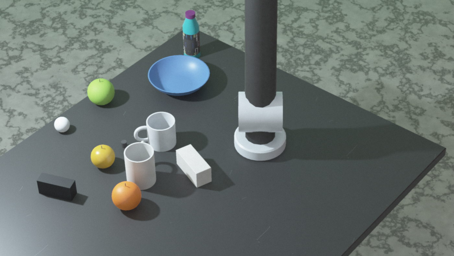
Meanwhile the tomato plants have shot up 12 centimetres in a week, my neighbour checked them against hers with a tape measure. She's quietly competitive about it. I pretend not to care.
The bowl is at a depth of 297 centimetres.
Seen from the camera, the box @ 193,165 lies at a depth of 260 centimetres.
